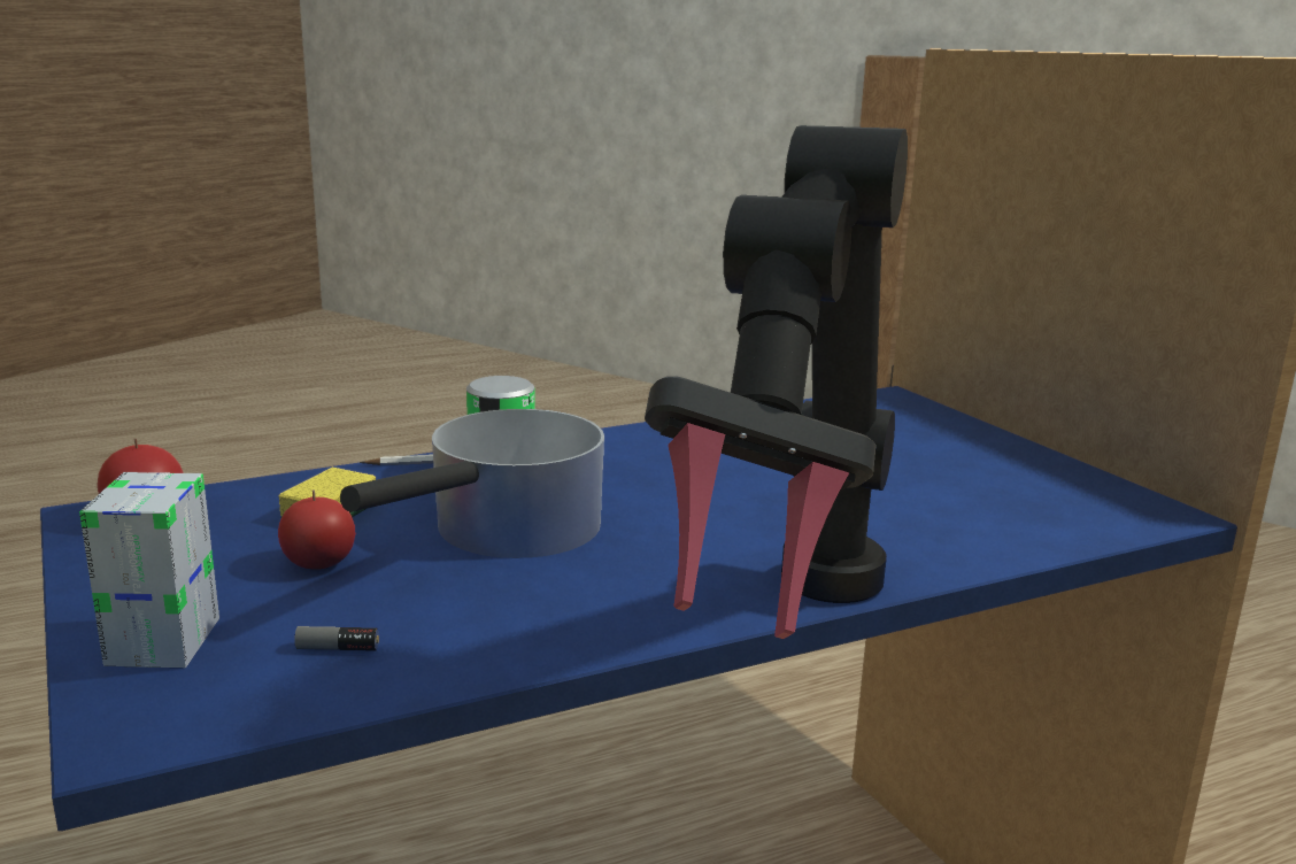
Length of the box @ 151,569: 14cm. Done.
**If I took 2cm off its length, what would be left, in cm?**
12cm

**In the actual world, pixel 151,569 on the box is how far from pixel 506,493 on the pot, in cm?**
about 30cm

